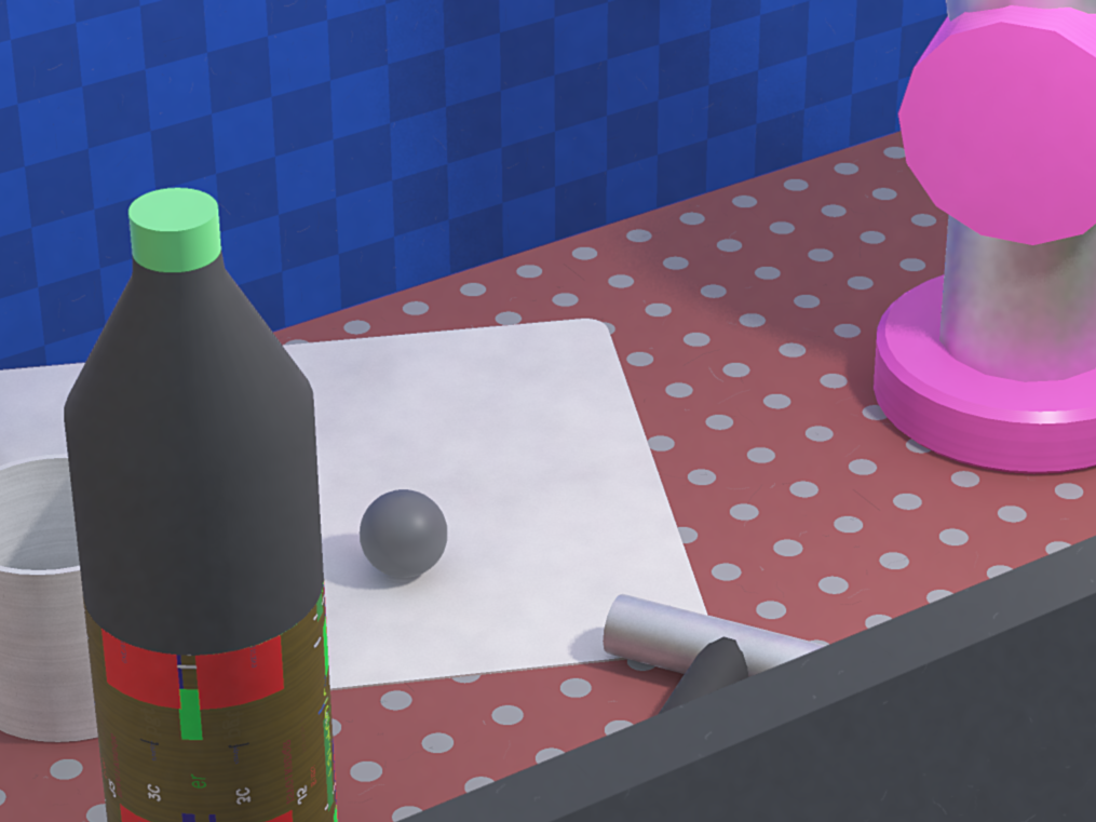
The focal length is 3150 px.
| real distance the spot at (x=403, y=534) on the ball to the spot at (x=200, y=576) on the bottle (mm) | 300 |
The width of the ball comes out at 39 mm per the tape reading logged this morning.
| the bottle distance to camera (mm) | 1103 |
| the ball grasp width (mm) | 39 |
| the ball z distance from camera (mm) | 1399 |
